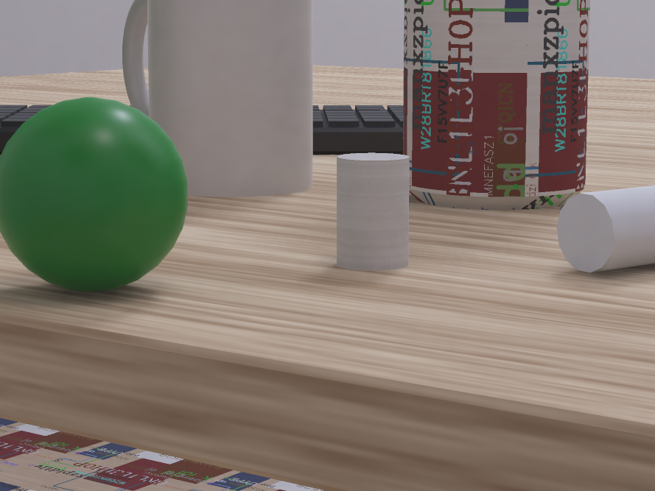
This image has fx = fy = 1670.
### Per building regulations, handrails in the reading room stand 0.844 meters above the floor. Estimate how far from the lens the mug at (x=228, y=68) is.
Roughly 0.694 meters.

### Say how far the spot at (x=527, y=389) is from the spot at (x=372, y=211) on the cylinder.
Roughly 0.157 meters in a straight line.

